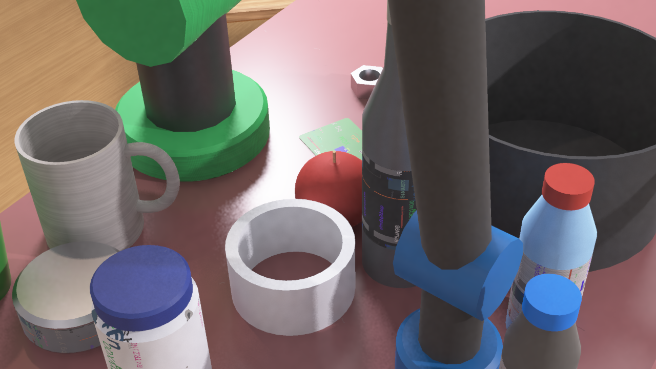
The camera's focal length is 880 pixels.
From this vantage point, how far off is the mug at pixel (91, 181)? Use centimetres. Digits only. 64.2
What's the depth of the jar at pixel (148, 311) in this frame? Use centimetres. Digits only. 49.3
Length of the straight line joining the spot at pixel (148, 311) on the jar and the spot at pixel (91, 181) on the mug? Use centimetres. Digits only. 18.1
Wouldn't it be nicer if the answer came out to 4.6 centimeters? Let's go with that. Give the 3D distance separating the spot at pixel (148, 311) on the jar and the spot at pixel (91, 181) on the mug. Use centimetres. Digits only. 18.1
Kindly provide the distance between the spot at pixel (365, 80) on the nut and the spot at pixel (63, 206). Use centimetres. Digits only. 32.2
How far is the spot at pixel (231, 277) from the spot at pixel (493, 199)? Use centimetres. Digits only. 19.9
